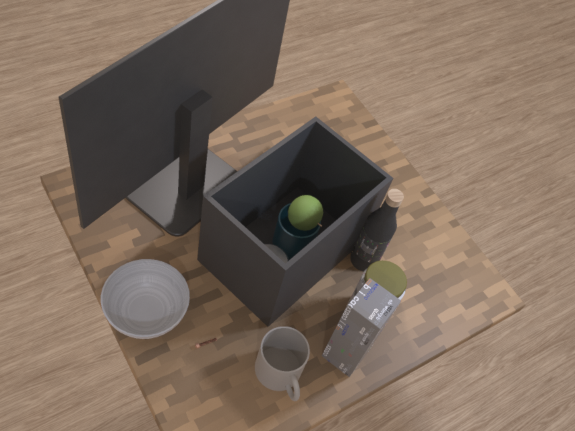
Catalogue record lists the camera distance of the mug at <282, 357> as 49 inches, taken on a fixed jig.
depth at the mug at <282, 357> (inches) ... 49
